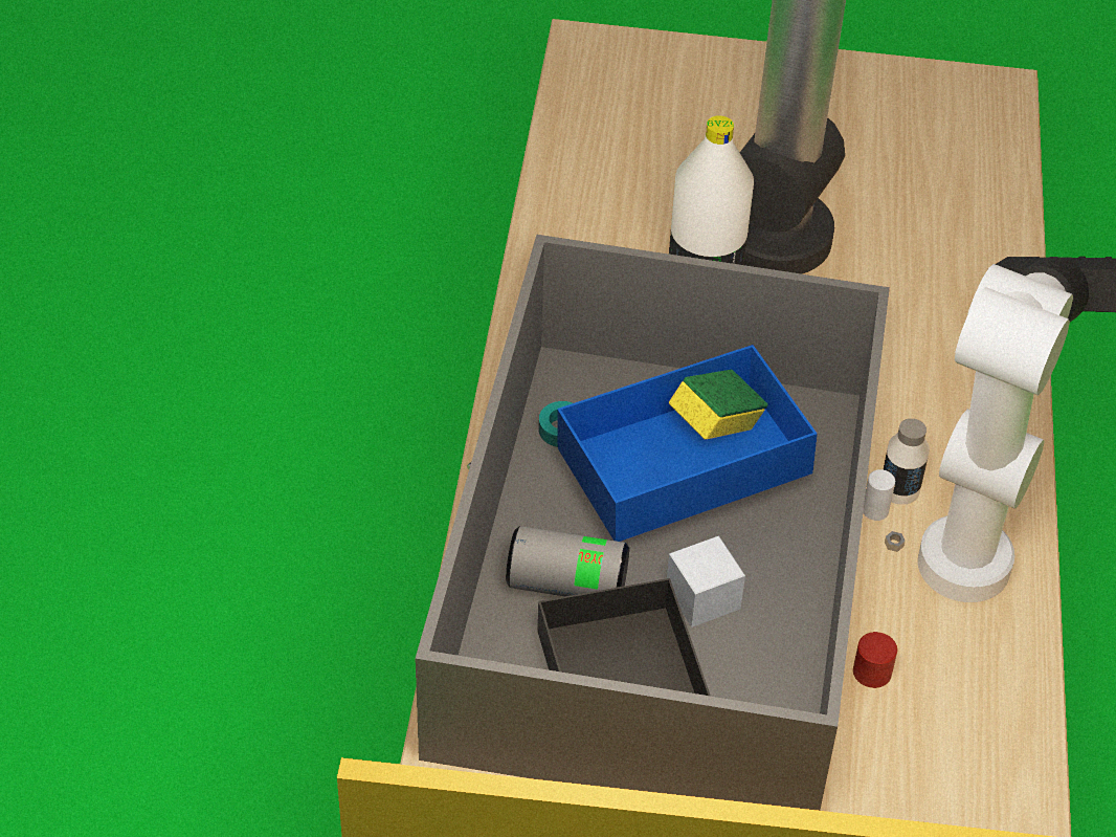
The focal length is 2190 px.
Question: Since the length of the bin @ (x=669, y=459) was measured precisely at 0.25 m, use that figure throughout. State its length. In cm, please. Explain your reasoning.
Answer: Real size = 25.0 cm (given)
So the length is 25.0 cm.
